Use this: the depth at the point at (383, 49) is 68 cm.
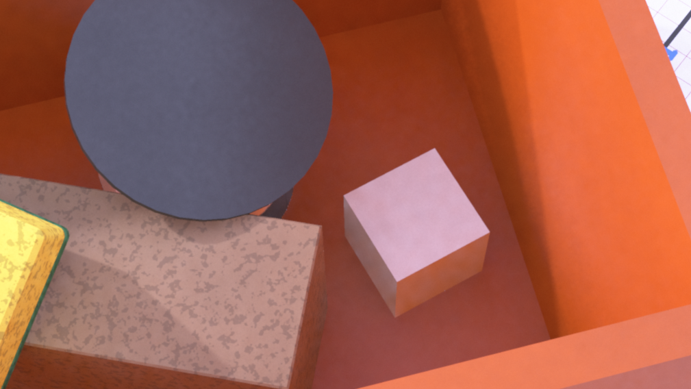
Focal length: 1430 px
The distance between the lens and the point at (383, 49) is 68 cm.
